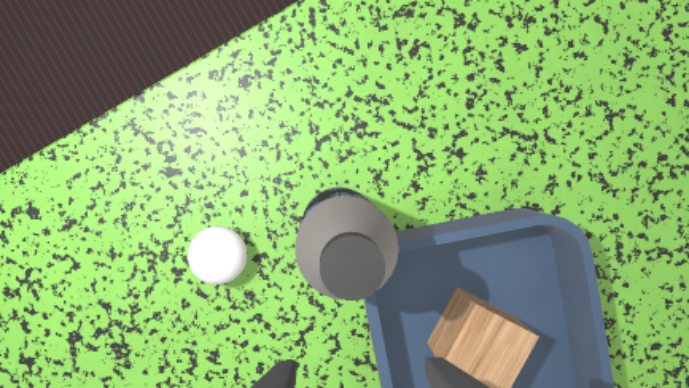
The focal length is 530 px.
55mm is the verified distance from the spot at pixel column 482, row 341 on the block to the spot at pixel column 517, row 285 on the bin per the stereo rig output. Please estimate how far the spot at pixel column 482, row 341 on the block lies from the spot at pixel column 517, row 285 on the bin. 55mm.
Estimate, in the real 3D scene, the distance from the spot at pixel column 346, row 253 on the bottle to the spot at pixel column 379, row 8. Roughly 183mm.
